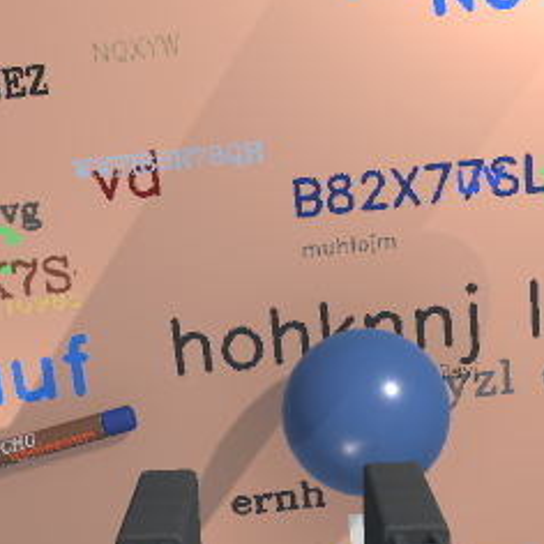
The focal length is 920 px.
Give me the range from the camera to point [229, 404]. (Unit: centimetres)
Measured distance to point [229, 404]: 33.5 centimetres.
That's 33.5 centimetres.
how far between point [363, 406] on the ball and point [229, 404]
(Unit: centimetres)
Straight line: 7.1 centimetres.
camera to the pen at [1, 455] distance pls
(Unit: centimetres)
32.6 centimetres from the camera.
